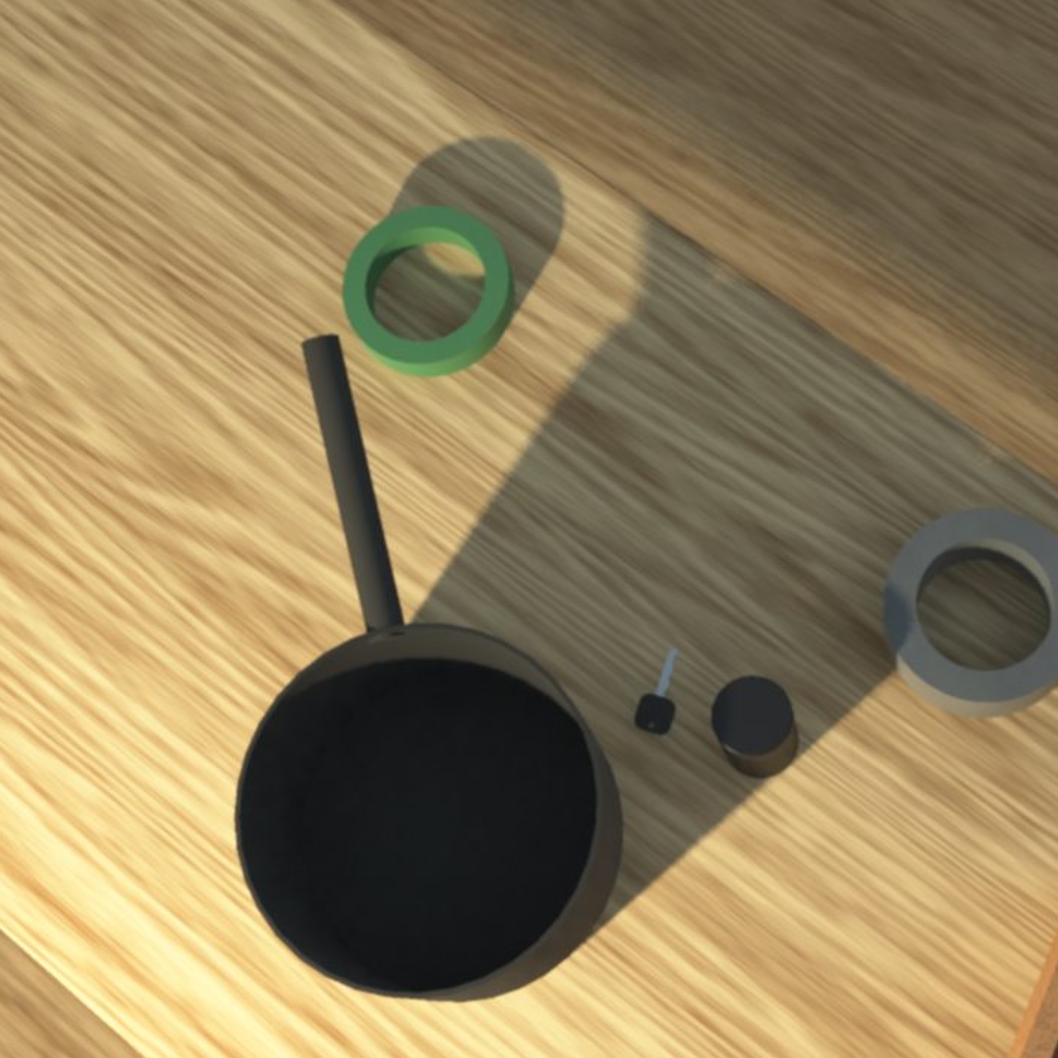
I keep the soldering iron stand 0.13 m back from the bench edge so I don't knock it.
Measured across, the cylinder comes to 0.042 m.
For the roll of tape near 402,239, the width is 0.103 m.
